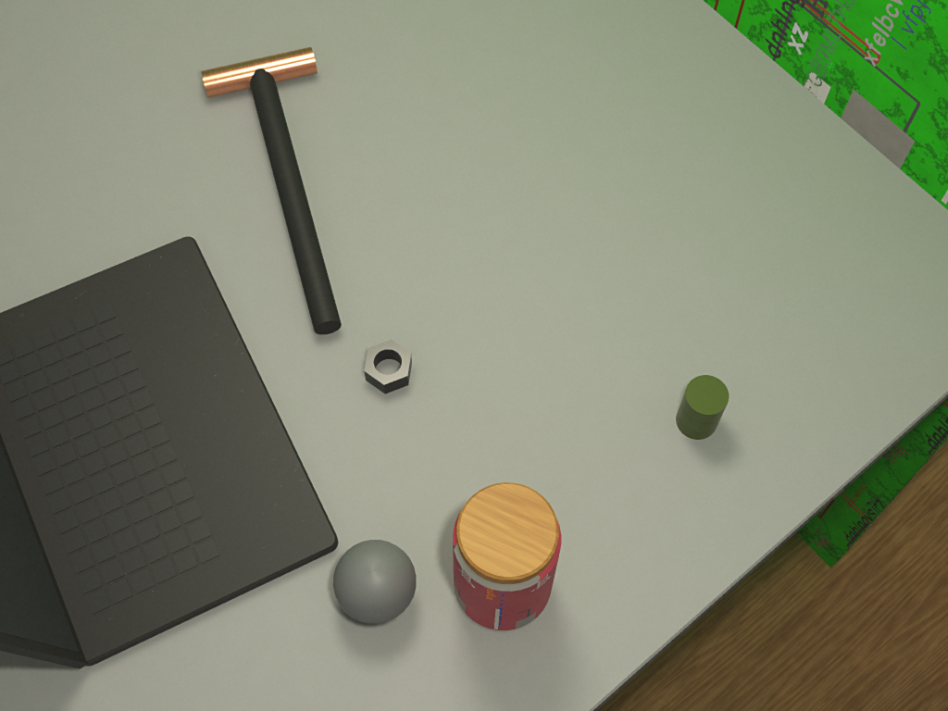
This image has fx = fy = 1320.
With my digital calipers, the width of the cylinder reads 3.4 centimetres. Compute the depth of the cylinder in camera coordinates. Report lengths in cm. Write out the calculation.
Physical size = 3.4 cm (your figure)
Endpoints: (682, 399), (721, 415)
Size in pixels = √((721 − 682)² + (415 − 399)²) = 42 px
Depth = focal length × physical size / size in pixels = 1320 × 3.4 / 42 = 106.9 cm
